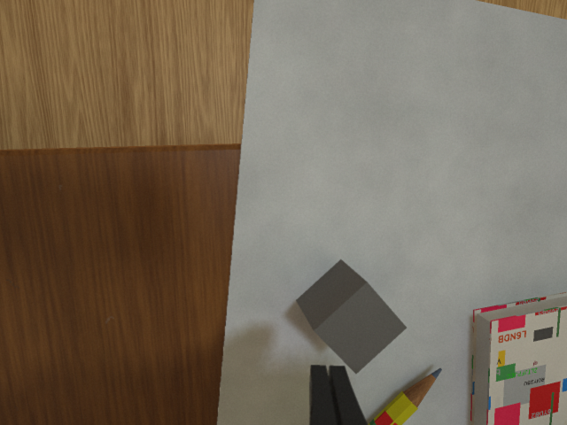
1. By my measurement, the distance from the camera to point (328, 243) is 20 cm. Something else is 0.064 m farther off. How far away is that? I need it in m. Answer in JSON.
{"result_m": 0.264}
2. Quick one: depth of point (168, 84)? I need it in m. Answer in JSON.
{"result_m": 0.819}
